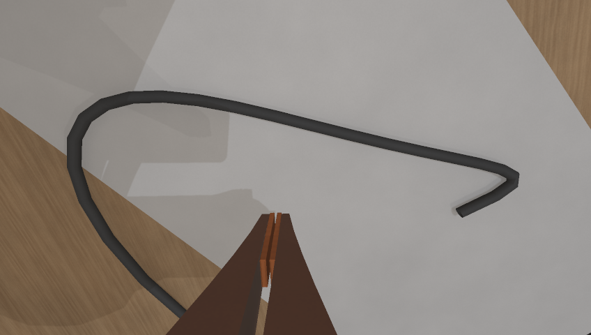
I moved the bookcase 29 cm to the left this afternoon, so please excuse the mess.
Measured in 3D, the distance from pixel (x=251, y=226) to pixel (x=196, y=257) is 4.6 cm.
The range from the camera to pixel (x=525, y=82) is 13.8 cm.
